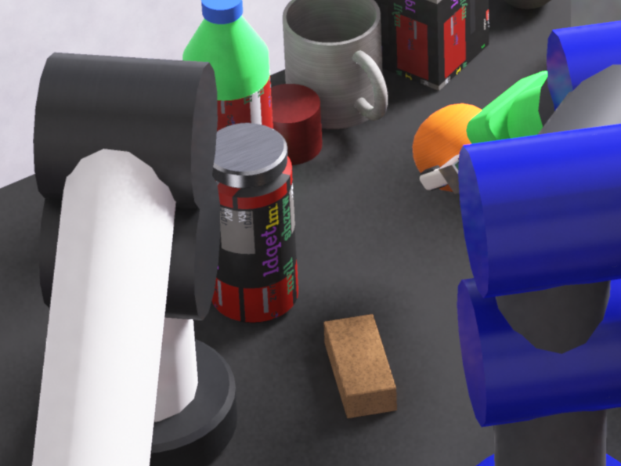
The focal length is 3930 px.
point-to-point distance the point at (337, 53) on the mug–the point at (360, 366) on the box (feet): 1
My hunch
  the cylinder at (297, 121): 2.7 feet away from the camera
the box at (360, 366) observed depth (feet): 9.1
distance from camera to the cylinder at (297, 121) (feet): 9.7
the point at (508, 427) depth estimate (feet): 8.4
